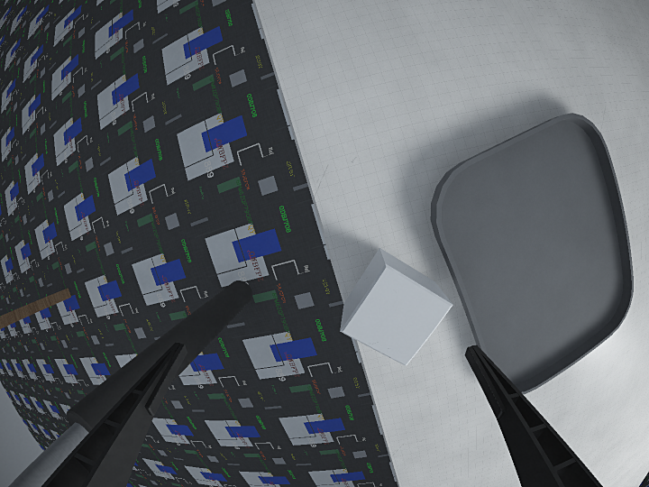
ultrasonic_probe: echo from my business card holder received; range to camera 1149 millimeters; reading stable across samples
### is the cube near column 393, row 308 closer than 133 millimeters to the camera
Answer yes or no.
no

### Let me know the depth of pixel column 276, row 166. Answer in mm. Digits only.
897

